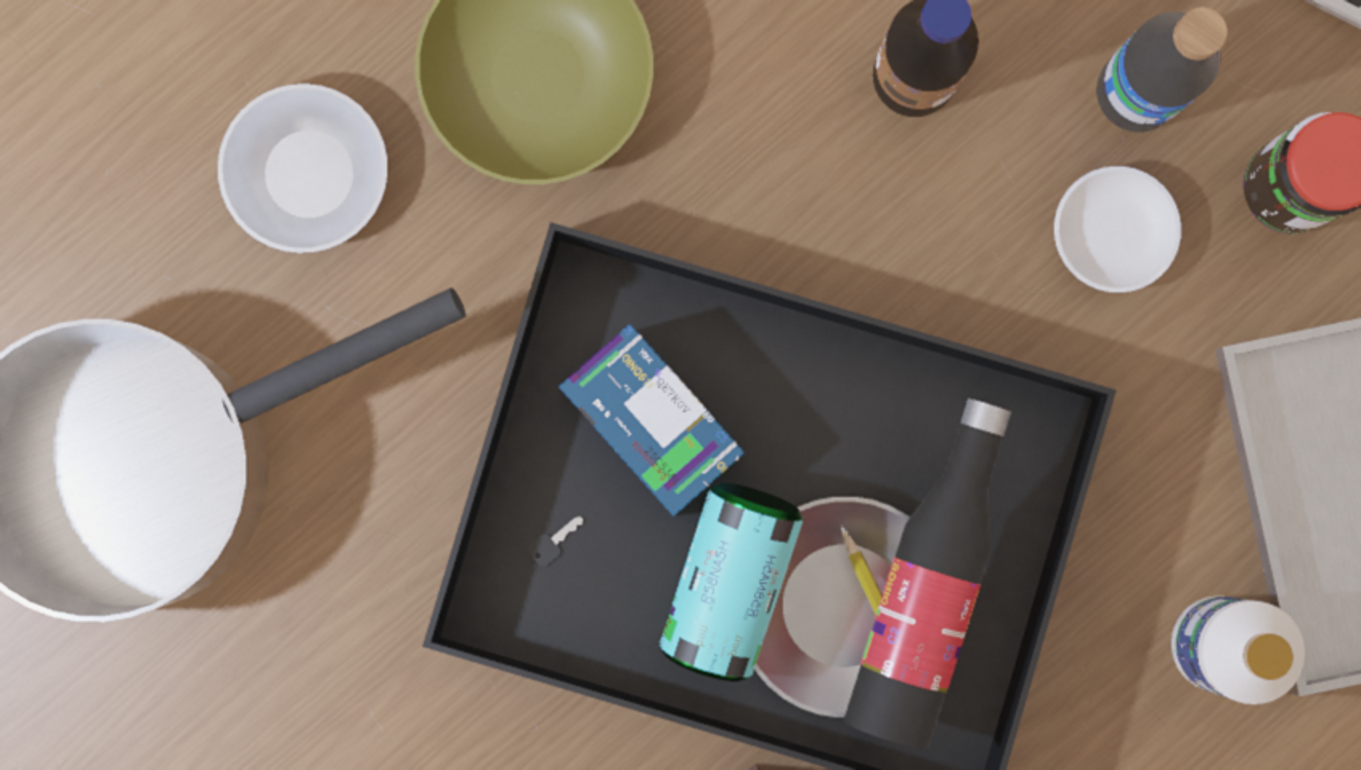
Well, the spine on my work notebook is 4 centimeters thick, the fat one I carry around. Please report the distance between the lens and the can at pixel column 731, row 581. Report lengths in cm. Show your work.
Physical size ≈ 6.3 cm
Edge pixels: (686, 568), (776, 597)
Apparent size = √((776 - 686)² + (597 - 568)²) = 95 px
Focal length ≈ 2630 px
Distance from the camera = focal length × physical size / apparent size = 2630 × 6.3 / 95 = 174.4 cm
